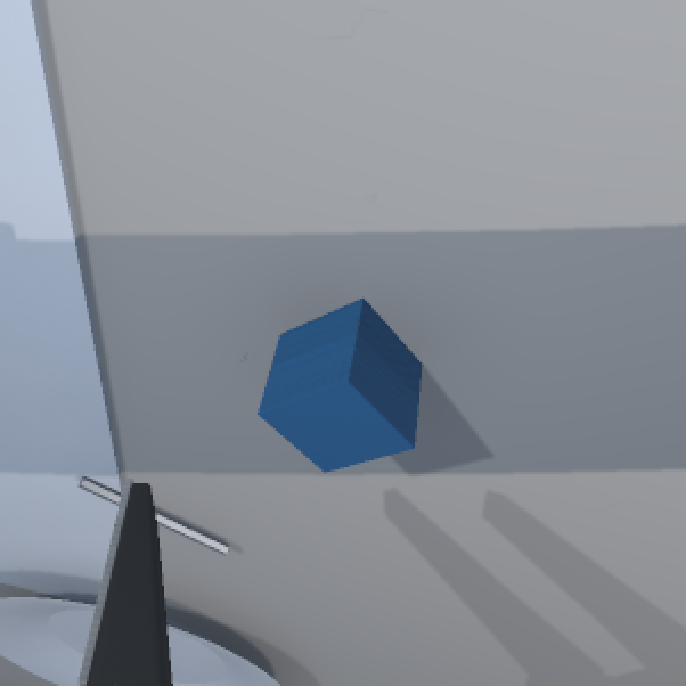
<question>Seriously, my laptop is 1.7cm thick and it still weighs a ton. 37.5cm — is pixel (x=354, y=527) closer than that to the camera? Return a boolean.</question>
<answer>true</answer>
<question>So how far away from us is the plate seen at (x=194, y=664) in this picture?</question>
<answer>about 45.8cm</answer>
